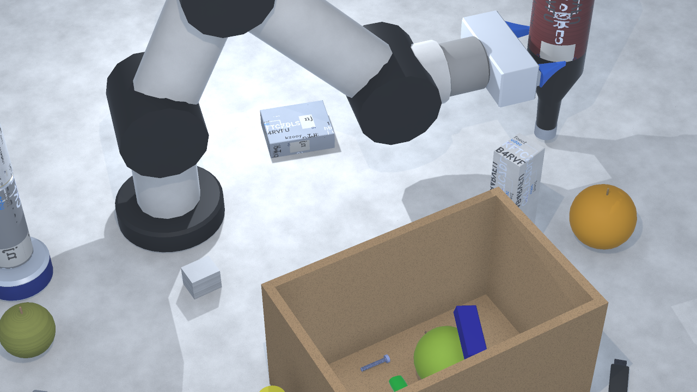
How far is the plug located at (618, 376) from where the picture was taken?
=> 1.4 meters.
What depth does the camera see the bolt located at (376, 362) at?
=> 1.42 meters.
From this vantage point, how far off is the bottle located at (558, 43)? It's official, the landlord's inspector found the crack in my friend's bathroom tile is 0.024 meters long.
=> 1.55 meters.
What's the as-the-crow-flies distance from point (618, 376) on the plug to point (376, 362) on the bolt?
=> 0.28 meters.
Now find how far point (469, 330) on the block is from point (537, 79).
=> 0.36 meters.
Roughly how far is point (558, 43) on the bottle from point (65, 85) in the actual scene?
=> 0.73 meters.
